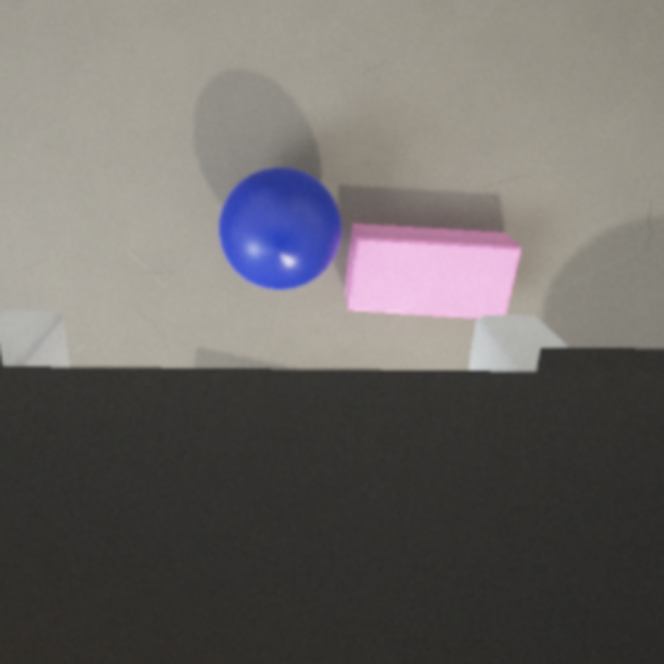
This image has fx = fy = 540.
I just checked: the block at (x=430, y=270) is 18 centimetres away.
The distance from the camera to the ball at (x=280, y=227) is 15 centimetres.
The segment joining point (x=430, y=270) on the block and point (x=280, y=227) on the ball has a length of 6 centimetres.
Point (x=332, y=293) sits 20 centimetres from the camera.
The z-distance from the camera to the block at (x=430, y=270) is 18 centimetres.
